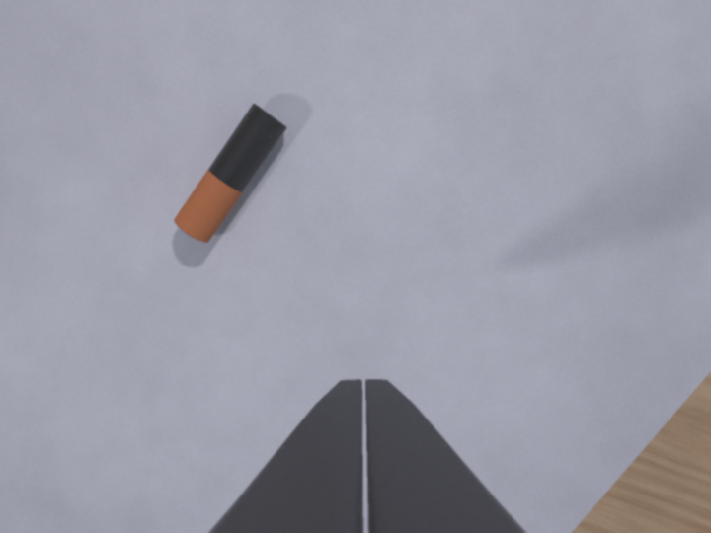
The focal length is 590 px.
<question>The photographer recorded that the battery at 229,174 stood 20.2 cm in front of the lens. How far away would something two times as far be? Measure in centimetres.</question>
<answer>40.4 cm</answer>
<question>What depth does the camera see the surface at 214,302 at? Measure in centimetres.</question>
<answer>roughly 22.3 cm</answer>
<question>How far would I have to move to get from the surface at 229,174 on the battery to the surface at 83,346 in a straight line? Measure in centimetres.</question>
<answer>roughly 9 cm</answer>
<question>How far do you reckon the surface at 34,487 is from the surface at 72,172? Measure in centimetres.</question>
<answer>roughly 12.6 cm</answer>
